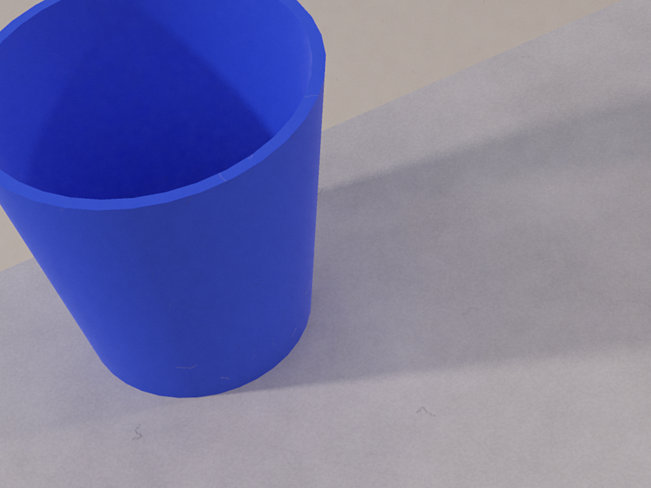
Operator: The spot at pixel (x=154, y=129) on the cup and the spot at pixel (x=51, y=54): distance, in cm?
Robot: About 3.6 centimetres
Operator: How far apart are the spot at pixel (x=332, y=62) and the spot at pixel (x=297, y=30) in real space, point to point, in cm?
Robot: About 112.2 centimetres
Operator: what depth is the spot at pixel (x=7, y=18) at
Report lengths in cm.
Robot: About 155.9 centimetres
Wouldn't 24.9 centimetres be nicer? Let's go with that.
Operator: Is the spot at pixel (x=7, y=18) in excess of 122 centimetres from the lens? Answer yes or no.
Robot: Yes
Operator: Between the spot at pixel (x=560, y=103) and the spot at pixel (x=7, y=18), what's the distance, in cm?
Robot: About 122.6 centimetres
